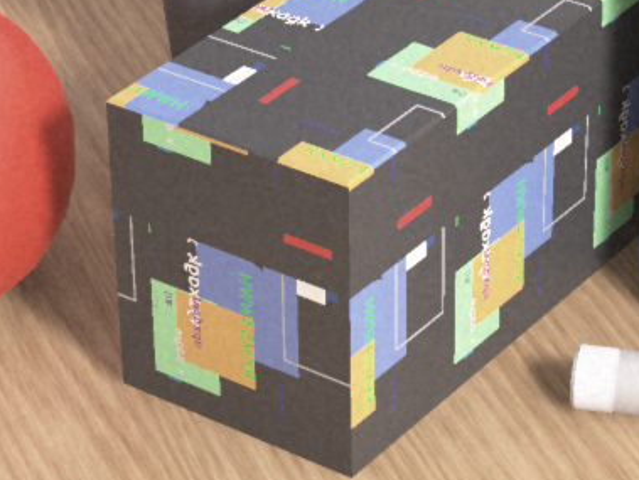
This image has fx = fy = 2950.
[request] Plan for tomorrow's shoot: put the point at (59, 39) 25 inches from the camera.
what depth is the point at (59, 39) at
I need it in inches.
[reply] 32.3
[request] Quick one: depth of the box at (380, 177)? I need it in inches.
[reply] 24.1
